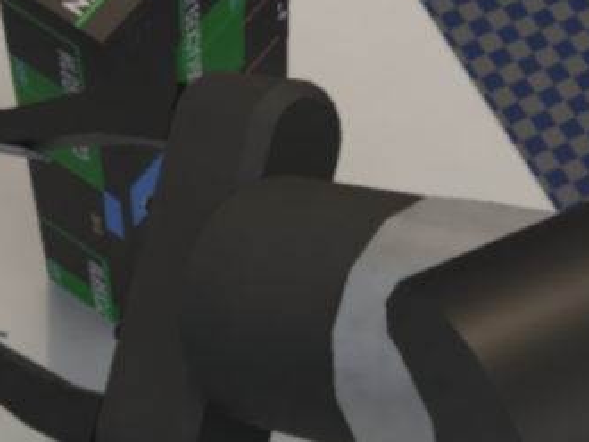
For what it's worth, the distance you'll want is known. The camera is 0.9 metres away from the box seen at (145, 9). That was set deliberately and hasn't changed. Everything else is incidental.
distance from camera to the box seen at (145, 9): 0.9 metres
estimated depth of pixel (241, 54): 1.023 metres
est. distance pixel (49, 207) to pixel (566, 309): 0.49 metres
